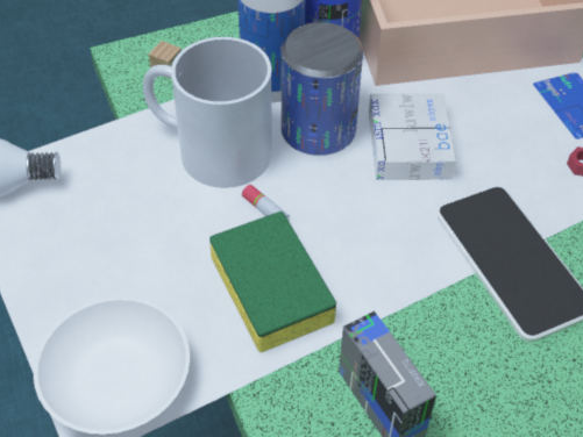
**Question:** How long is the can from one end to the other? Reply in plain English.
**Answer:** close to 12.5 cm

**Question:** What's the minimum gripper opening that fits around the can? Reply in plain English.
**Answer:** Looks like 7.1 cm.

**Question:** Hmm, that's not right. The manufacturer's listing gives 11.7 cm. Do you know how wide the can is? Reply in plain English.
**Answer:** 11.7 cm wide.

